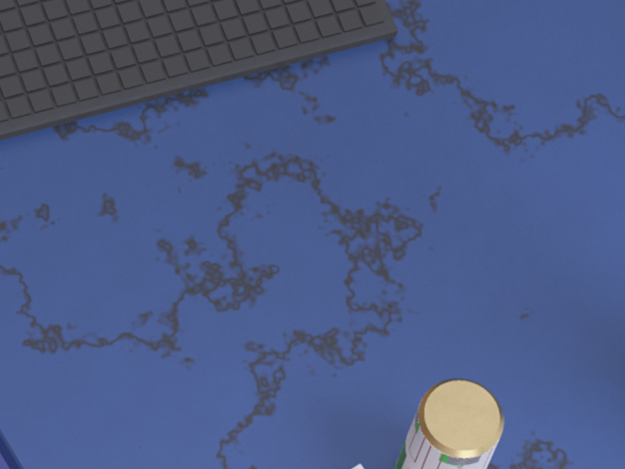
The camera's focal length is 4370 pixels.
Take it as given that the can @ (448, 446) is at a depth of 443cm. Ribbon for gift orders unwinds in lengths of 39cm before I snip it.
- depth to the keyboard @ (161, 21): 476cm.
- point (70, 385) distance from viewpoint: 458cm.
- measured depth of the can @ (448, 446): 443cm.
